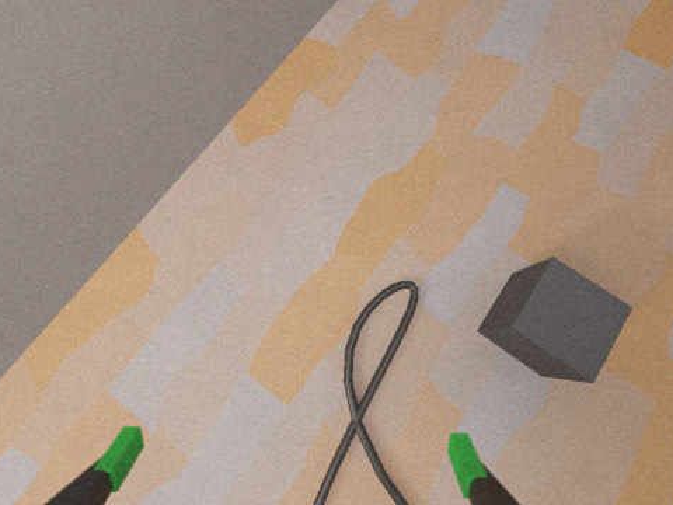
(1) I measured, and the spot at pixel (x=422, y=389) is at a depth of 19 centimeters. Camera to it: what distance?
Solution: It's 19 centimeters away.
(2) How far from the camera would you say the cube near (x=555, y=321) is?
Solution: 16.2 centimeters.
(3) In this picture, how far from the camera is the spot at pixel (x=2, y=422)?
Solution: The camera is 17.9 centimeters from the spot at pixel (x=2, y=422).
